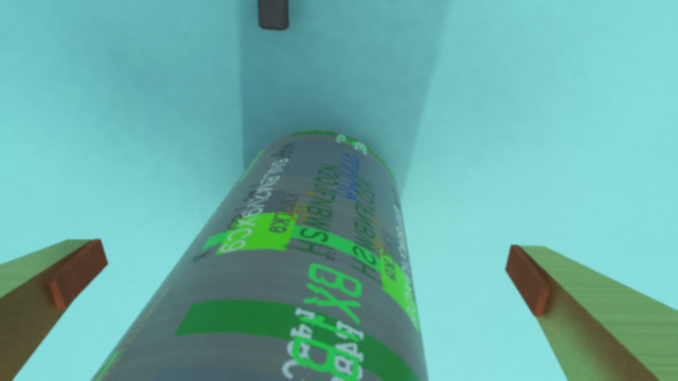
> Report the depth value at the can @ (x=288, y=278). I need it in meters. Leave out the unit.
0.066
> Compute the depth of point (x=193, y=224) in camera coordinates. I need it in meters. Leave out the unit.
0.17
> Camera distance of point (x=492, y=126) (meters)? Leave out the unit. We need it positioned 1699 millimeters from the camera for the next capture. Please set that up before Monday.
0.14
